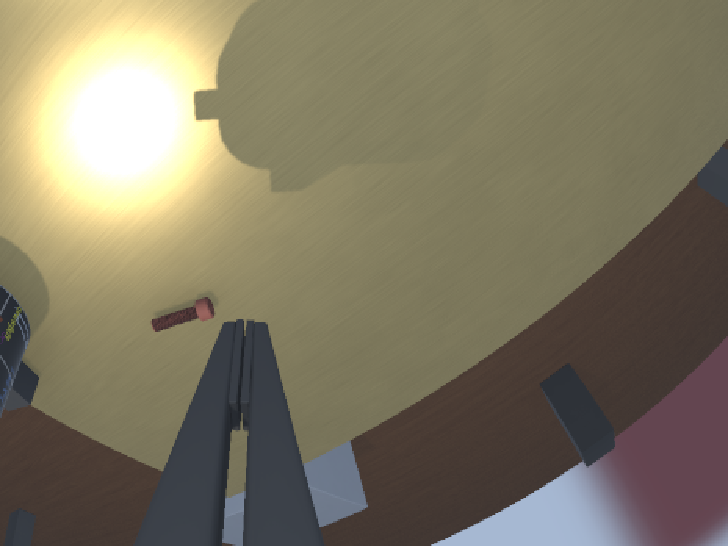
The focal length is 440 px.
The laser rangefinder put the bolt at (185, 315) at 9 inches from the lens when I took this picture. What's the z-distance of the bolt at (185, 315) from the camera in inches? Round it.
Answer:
9
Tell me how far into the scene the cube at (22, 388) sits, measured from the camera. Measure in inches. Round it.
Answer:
9
